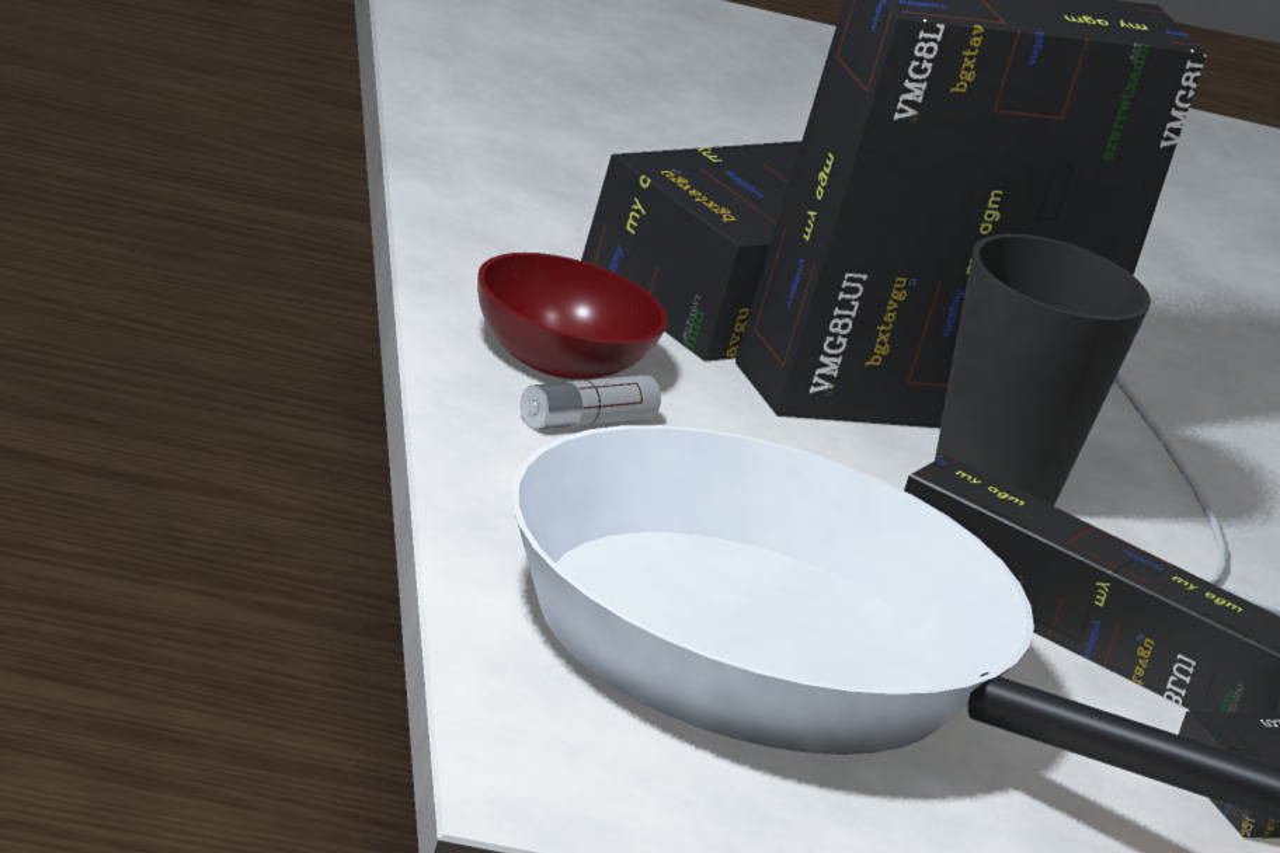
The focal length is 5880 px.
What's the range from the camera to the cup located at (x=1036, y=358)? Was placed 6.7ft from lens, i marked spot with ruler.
That's 6.7ft.

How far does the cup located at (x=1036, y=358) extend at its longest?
0.3ft.

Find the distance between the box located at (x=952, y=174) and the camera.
It's 6.8ft away.

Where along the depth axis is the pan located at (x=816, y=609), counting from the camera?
The camera is 6.4ft from the pan located at (x=816, y=609).

